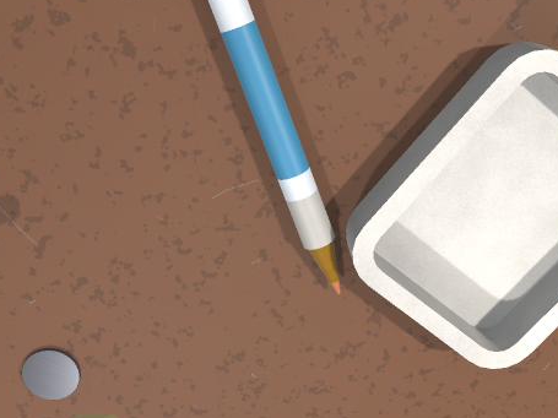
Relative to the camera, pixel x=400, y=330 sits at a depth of 309 millimeters.
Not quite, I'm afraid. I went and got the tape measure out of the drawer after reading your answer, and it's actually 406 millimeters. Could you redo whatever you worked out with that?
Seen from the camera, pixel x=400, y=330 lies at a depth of 406 millimeters.
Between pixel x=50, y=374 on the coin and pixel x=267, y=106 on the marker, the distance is 198 millimeters.
